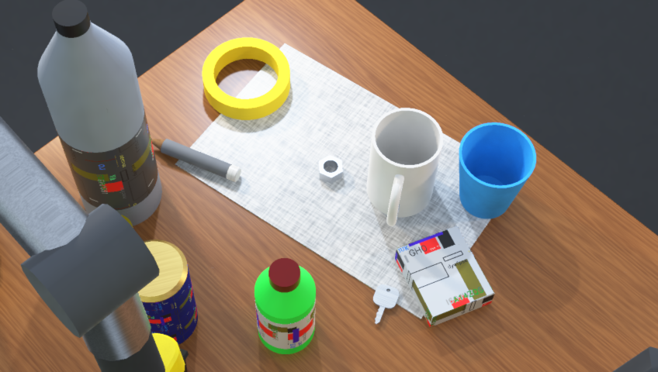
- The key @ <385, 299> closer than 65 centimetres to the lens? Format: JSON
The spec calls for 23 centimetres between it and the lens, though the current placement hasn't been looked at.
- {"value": false}
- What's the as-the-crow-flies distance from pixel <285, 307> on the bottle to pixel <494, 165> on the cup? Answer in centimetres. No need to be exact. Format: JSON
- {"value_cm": 32}
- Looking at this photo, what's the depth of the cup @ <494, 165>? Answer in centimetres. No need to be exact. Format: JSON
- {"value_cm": 118}
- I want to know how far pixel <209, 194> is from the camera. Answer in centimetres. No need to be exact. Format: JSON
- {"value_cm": 118}
